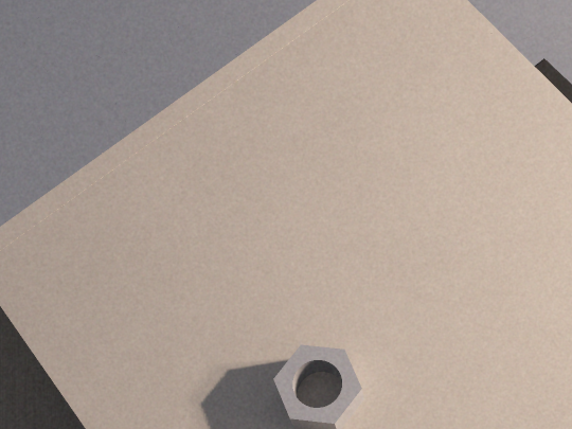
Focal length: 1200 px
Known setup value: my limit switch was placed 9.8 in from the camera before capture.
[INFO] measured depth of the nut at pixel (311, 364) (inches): 23.6
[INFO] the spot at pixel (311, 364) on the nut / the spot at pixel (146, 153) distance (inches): 6.4
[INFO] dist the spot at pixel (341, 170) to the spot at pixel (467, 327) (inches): 4.4
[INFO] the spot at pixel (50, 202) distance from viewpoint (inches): 26.4
